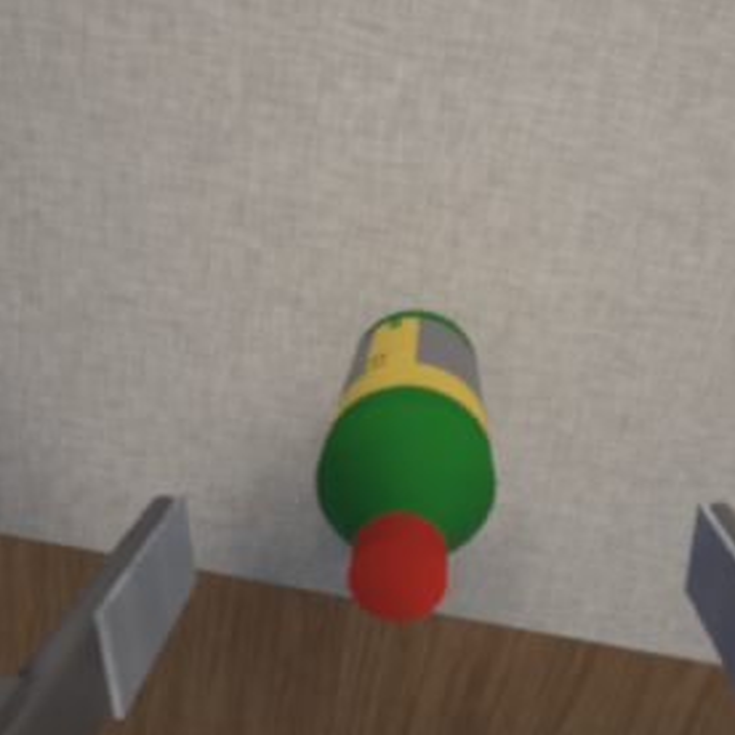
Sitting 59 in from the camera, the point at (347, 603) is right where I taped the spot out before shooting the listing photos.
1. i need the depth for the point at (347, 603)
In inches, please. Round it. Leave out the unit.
59
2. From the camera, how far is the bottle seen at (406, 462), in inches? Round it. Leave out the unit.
10
